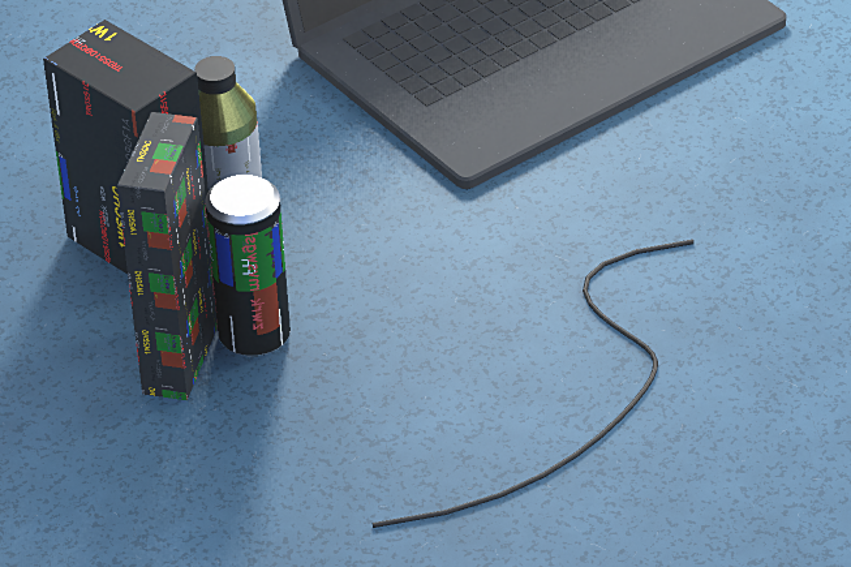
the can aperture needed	0.05 meters
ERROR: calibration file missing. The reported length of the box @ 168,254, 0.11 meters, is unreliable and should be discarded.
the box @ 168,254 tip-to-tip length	0.21 meters
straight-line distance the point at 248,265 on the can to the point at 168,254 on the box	0.08 meters
